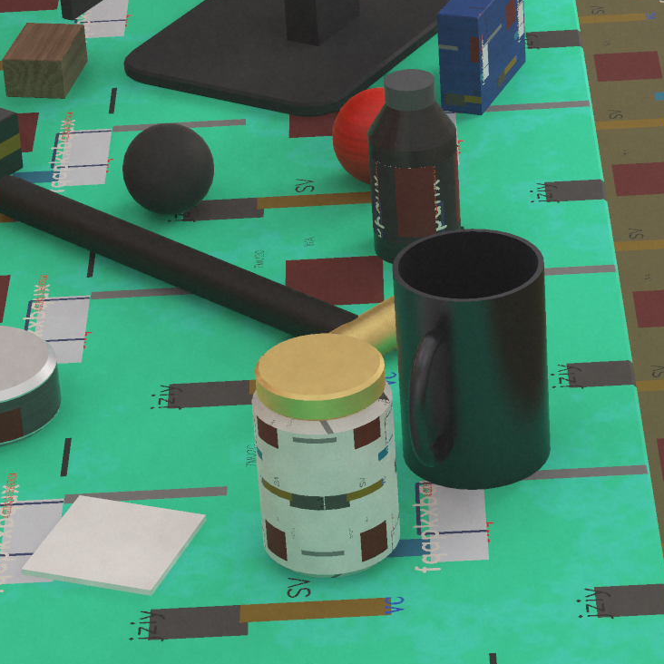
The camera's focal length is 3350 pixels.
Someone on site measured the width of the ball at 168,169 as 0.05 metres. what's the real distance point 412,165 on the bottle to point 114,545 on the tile 0.31 metres.
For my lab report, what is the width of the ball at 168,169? 0.05 metres.
